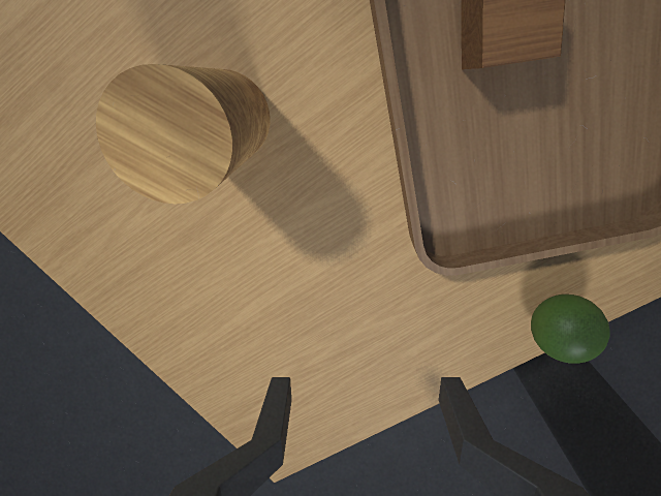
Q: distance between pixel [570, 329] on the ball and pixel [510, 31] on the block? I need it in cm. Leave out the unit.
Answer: 16.6
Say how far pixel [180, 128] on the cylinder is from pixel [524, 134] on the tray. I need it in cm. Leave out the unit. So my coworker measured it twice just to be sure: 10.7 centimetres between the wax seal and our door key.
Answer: 18.2
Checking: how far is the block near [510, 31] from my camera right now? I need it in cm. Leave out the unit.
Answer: 17.1
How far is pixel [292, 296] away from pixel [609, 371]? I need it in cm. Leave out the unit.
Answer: 126.6
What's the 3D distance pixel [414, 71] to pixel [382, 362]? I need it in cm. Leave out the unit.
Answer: 19.5
